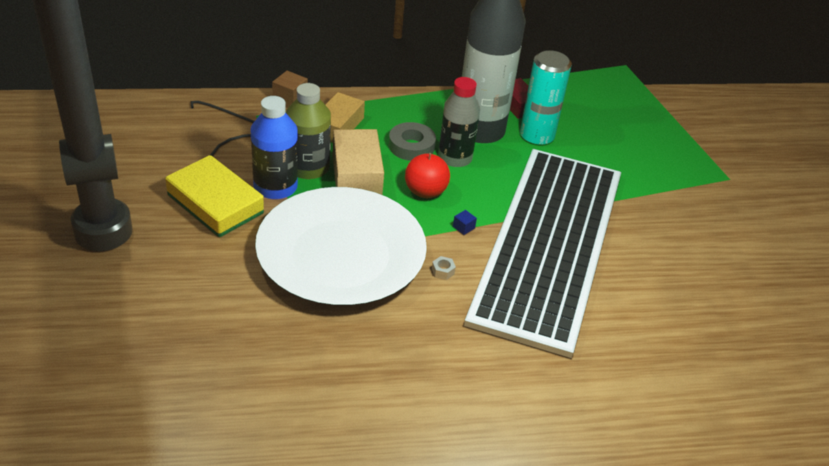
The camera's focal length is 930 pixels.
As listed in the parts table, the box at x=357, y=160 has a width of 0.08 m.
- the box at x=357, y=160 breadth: 0.08 m.
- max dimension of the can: 0.17 m.
